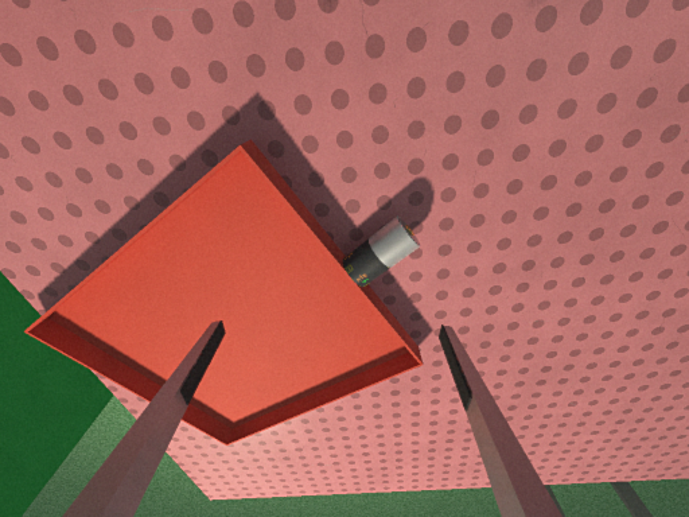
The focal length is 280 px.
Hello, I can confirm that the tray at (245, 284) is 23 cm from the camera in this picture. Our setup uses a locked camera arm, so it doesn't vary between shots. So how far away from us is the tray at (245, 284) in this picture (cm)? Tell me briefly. That's 23 cm.
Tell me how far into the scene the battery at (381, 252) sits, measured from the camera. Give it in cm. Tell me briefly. 18.8 cm from the camera.
